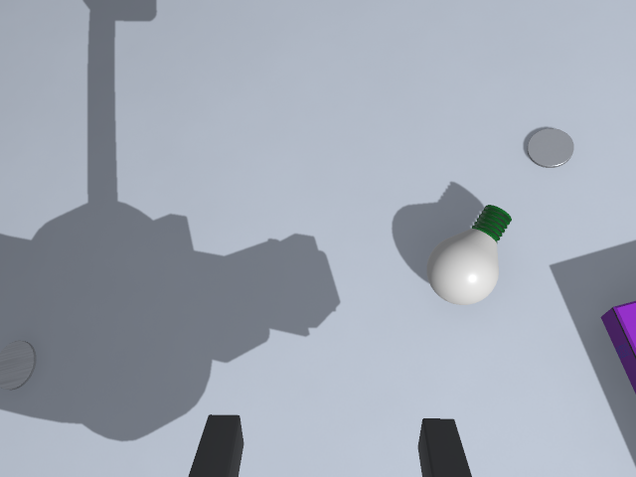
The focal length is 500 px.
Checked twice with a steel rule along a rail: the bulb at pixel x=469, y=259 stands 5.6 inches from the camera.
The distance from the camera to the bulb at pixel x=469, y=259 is 5.6 inches.
